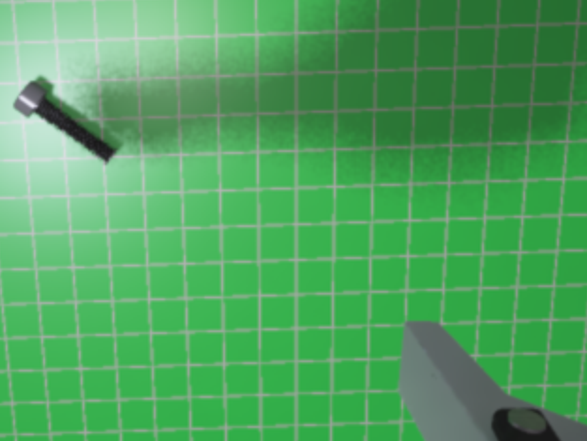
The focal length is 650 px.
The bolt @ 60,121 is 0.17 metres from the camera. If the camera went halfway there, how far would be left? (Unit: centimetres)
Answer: 8.5
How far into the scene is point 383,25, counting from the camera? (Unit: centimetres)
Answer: 18.4
